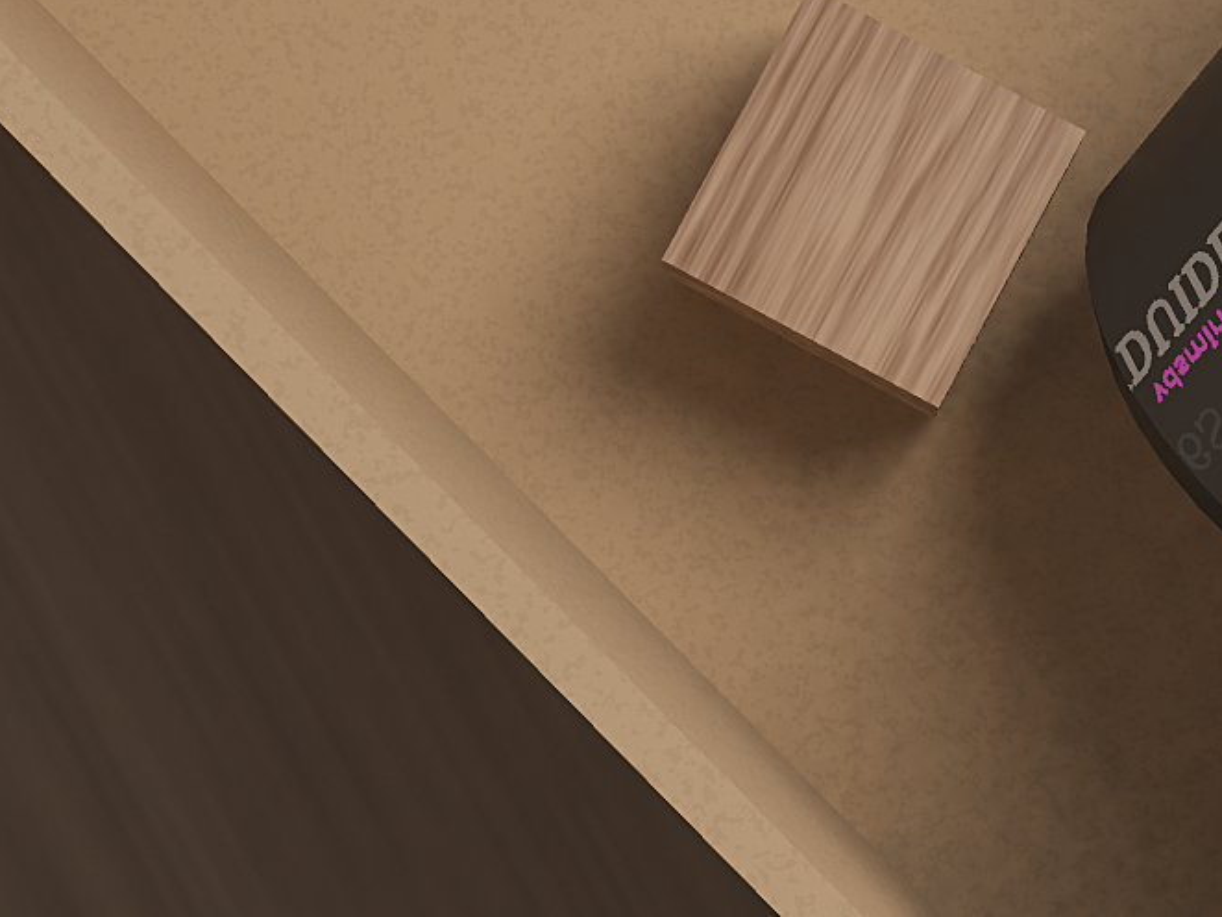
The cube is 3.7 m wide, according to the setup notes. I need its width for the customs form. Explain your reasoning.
3.7 m can't be right, so I'll go by the picture.
Depth ≈ 63.6 cm
Edges: (734, 127), (1010, 274)
Size in pixels = sqrt((1010 - 734)^2 + (274 - 127)^2) = 313 px
Focal length ≈ 5340 px
Actual size = depth * size in pixels / focal length = 63.6 * 313 / 5340 = 3.7 cm
